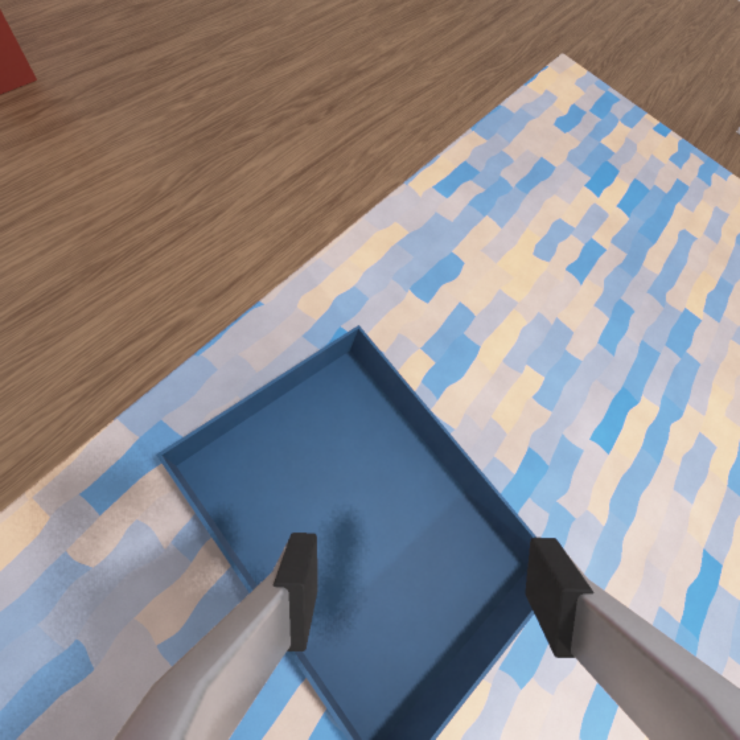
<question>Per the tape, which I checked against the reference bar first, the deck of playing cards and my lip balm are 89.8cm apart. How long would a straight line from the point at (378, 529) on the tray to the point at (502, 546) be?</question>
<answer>Approx. 10.1cm.</answer>
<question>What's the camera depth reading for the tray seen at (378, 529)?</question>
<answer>Approx. 30.9cm.</answer>
